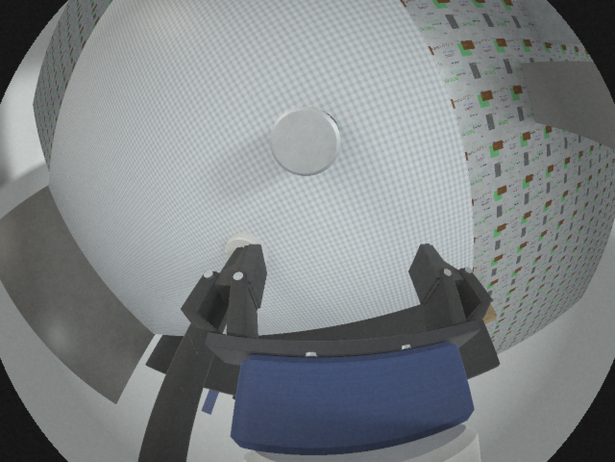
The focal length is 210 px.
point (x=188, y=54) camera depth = 223 mm
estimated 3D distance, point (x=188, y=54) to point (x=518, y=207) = 2041 mm
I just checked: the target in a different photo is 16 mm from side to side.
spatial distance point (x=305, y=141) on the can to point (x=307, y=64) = 155 mm
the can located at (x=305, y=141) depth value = 192 mm
